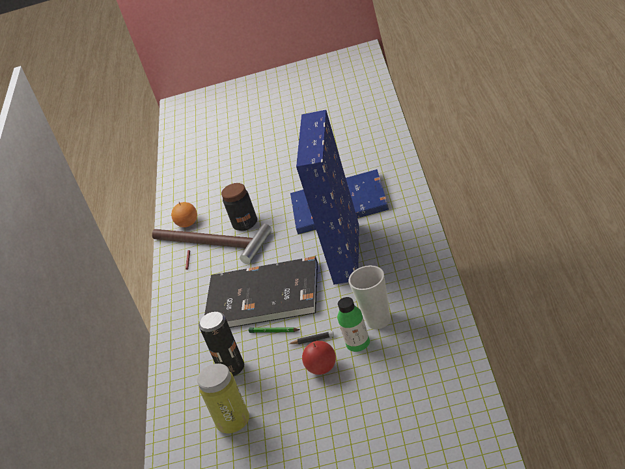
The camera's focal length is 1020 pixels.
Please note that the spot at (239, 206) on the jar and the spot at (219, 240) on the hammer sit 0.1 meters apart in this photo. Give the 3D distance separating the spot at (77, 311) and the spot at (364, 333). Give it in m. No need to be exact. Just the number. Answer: 1.3
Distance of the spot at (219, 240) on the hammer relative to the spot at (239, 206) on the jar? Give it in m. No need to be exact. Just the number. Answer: 0.1
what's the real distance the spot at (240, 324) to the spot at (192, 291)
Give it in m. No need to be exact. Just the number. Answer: 0.2
